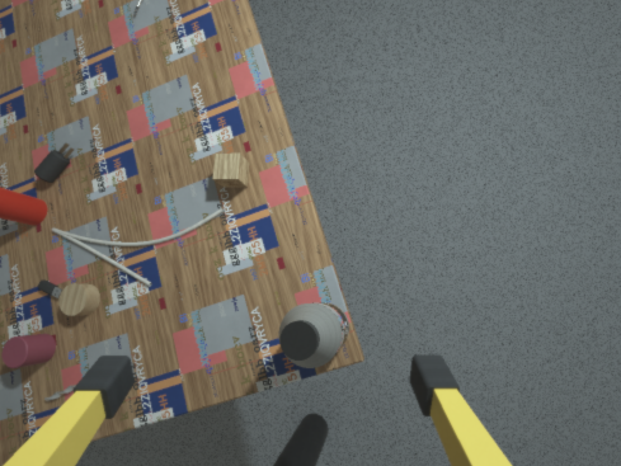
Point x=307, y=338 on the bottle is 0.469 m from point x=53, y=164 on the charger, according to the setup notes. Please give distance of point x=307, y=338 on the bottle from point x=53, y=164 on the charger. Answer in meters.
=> 0.469
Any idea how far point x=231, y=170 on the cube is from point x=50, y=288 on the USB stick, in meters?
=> 0.305
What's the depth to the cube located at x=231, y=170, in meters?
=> 0.445
